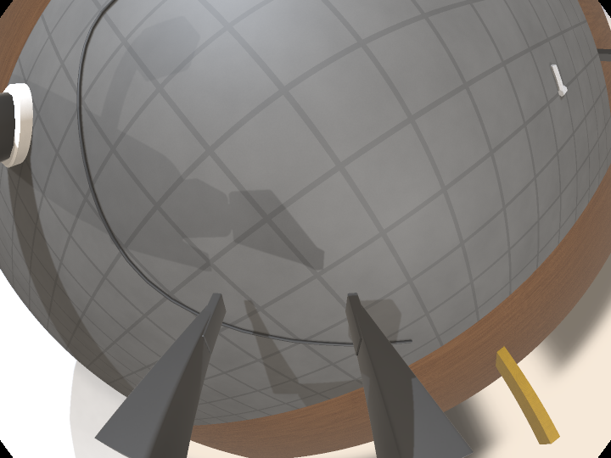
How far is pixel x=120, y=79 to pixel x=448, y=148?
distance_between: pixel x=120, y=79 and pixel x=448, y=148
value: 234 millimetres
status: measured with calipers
234 millimetres
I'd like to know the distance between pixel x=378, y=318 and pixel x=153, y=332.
234 millimetres
